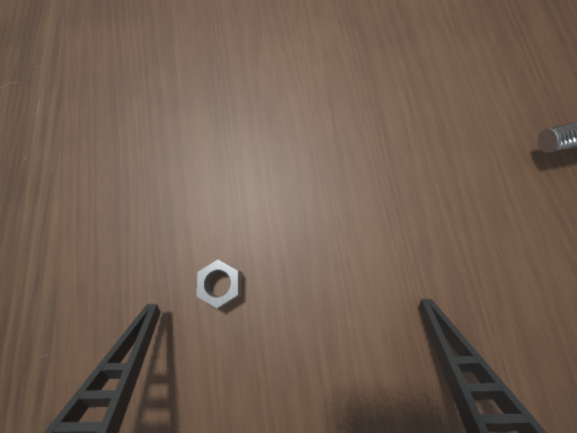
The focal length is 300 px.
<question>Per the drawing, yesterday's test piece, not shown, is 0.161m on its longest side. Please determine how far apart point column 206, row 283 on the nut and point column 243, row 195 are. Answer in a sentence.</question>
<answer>The Euclidean distance from point column 206, row 283 on the nut to point column 243, row 195 measures 0.041m.</answer>
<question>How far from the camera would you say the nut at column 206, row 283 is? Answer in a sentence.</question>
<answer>The nut at column 206, row 283 has a depth from the camera of 0.121m.</answer>
